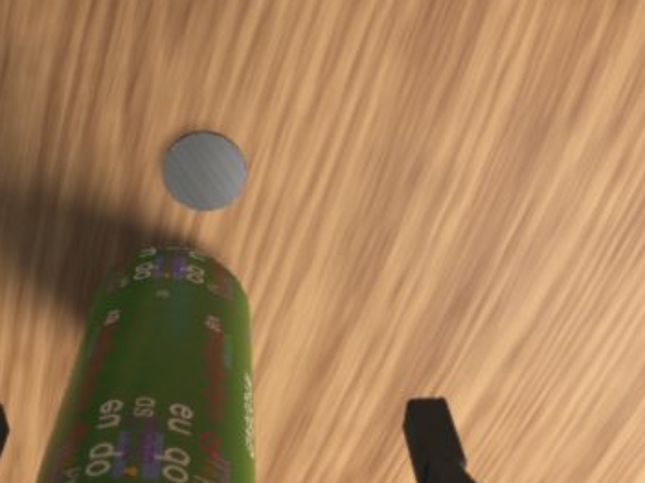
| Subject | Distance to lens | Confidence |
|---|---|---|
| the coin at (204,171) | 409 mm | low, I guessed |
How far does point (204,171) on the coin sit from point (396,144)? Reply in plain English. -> I get 59 mm.
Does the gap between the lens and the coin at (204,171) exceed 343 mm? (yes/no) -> No.
